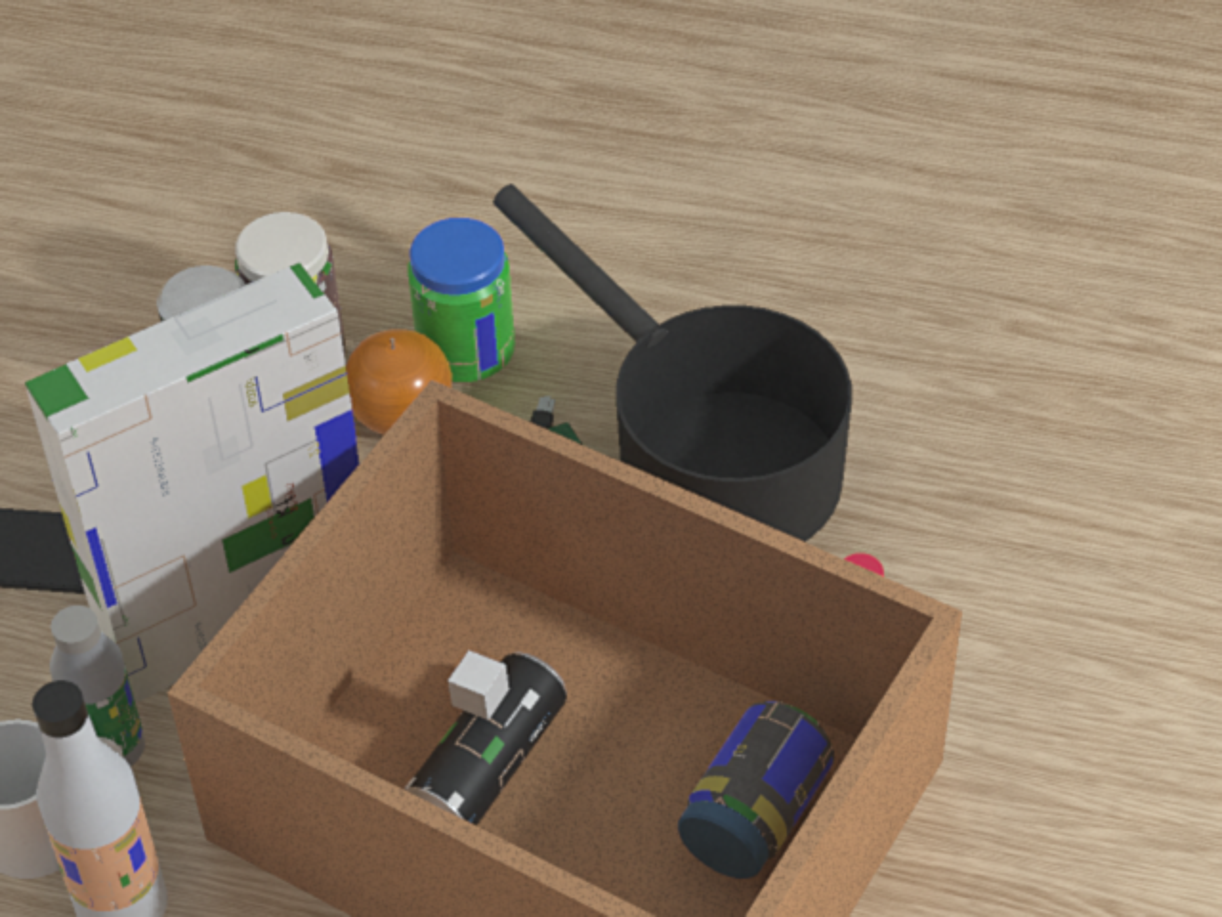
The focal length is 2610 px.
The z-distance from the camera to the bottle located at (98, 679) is 1.71 metres.
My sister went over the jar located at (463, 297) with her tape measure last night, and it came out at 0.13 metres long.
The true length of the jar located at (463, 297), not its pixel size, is 0.13 metres.
